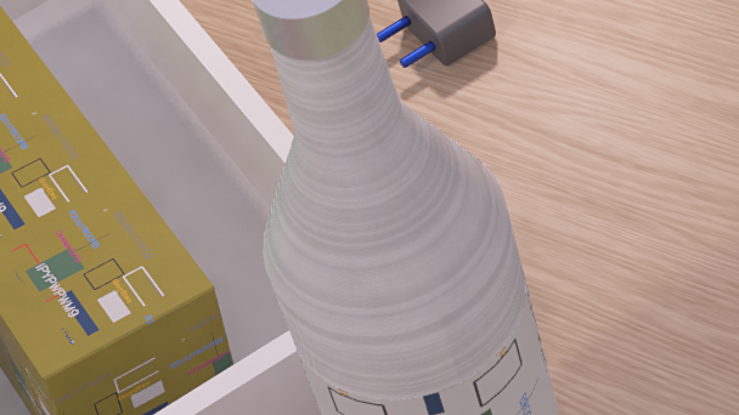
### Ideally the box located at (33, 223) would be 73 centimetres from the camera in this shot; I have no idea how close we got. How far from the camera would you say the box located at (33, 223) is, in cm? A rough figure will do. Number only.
92

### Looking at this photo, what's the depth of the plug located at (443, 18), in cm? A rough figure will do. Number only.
103

